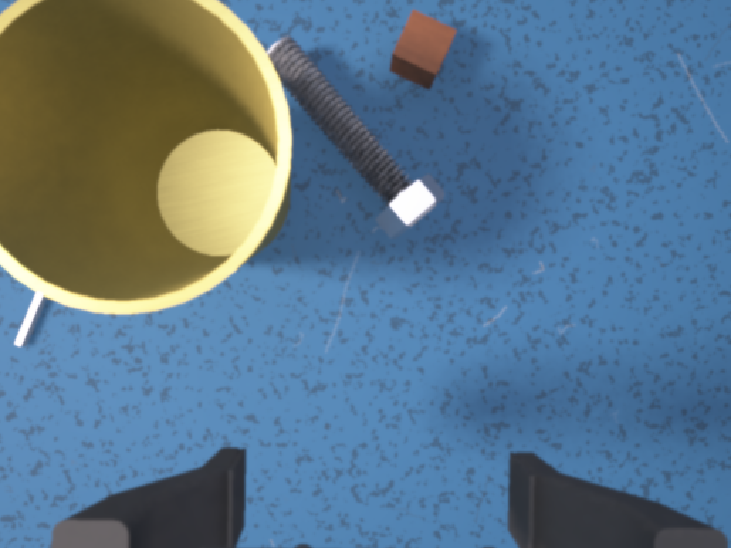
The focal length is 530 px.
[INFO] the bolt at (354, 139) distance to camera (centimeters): 21
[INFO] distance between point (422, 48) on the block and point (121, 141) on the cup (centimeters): 11.9
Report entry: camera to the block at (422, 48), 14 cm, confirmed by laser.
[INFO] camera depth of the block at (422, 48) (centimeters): 14
